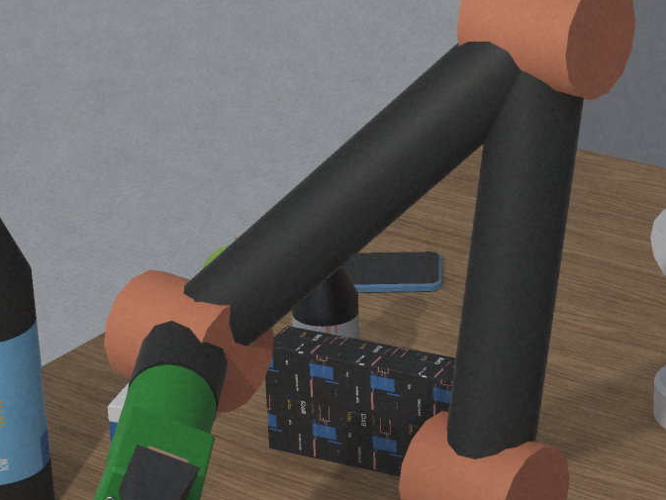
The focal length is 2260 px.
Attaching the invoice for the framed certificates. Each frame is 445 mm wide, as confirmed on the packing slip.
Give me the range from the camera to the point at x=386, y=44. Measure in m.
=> The point at x=386, y=44 sits 4.94 m from the camera.
